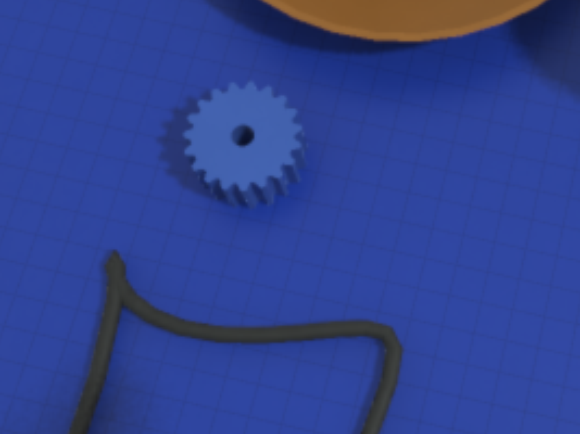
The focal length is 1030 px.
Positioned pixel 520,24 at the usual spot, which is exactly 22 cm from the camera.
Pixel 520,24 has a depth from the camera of 22 cm.
